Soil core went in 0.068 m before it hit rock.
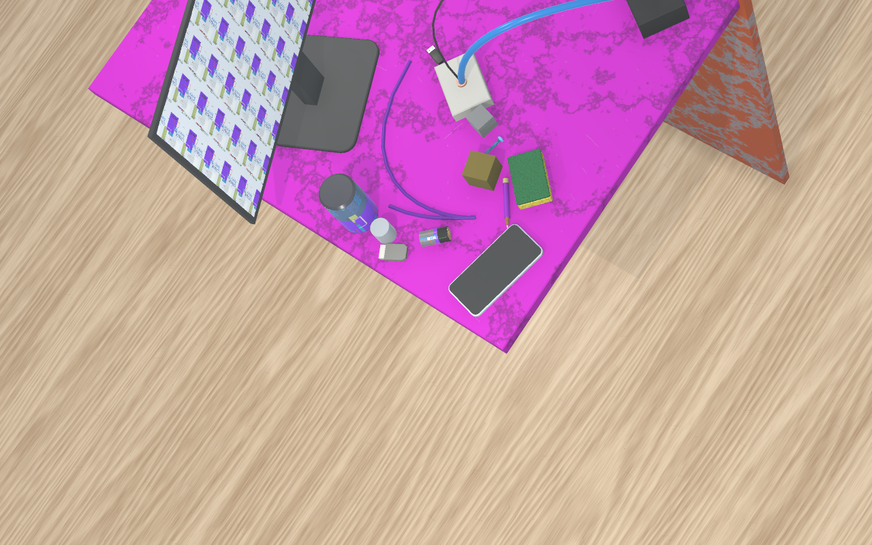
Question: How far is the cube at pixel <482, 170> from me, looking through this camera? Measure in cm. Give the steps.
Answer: True size ≈ 5.9 cm
Endpoints: (465, 165), (498, 176)
Apparent size = √((498 - 465)² + (176 - 165)²) = 35 px
Focal length ≈ 1500 px
Distance = focal length × true size / apparent size = 1500 × 5.9 / 35 = 252.9 cm
